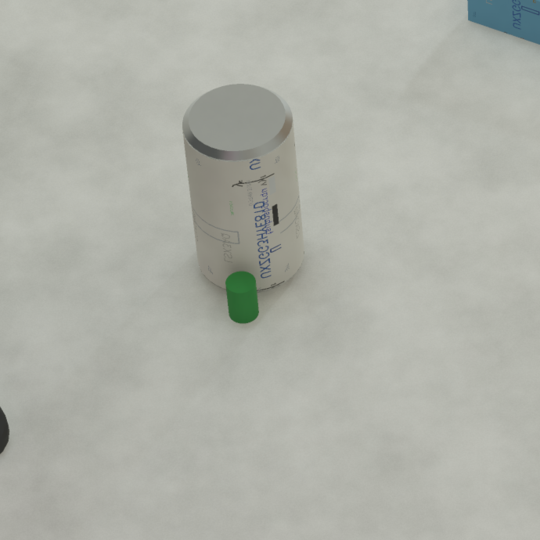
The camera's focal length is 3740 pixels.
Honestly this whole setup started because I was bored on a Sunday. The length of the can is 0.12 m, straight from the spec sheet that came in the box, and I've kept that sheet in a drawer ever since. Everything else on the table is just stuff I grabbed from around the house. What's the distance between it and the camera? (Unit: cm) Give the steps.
Physical span ≈ 12.0 cm (your figure)
Endpoints: (234, 85), (251, 273)
Apparent span = √((251 - 234)² + (273 - 85)²) = 189 px
Depth = focal length × physical span / apparent span = 3740 × 12.0 / 189 = 237.5 cm
